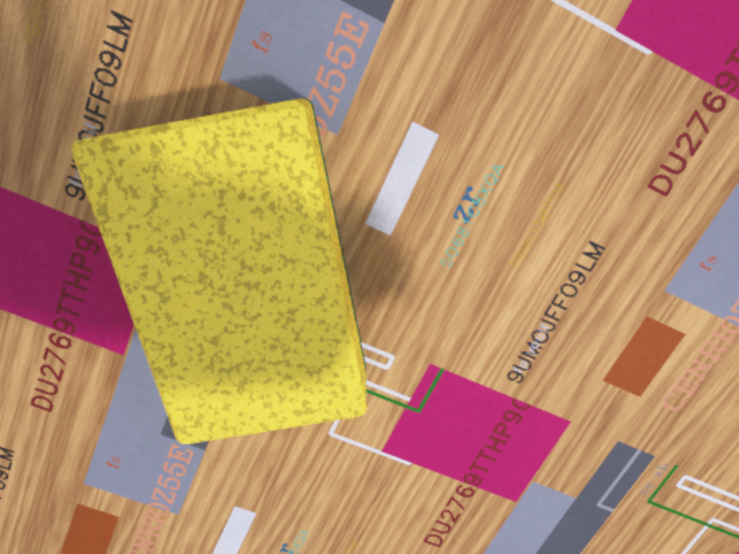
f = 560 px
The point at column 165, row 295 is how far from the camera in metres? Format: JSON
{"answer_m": 0.175}
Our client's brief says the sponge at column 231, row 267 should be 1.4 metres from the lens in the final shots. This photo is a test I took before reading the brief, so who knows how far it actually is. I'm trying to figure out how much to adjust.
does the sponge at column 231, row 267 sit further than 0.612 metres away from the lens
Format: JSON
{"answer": false}
